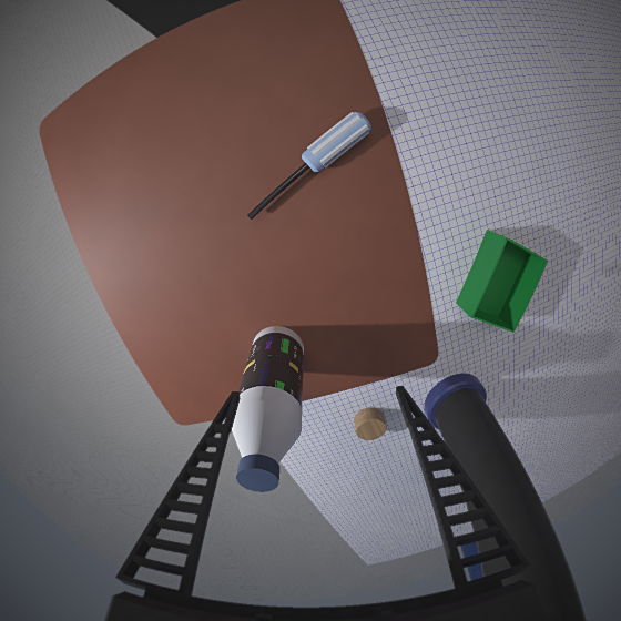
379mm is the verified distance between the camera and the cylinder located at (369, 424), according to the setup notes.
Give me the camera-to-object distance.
379mm
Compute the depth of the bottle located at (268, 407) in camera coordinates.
229mm
